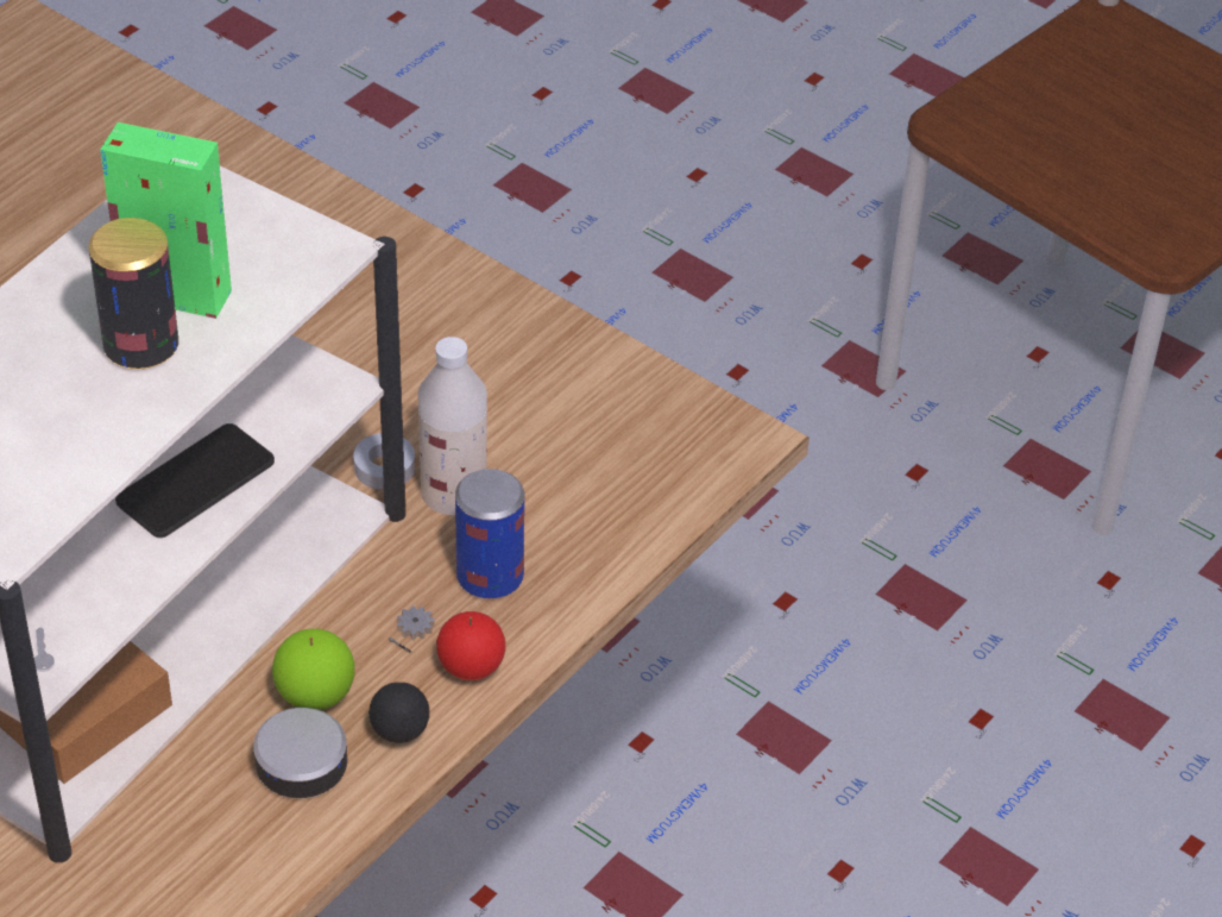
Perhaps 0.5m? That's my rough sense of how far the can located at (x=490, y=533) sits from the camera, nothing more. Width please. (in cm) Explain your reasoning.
Distance from the camera ≈ 260.1 cm
Edge pixels: (455, 534), (523, 534)
Apparent size = 523 - 455 = 68 px
Focal length ≈ 2730 px
Actual size = distance from the camera · apparent size / focal length = 260.1 · 68 / 2730 = 6.5 cm
